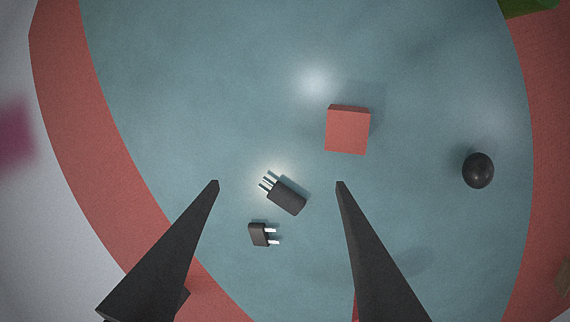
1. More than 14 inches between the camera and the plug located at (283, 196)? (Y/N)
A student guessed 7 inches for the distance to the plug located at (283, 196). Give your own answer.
N
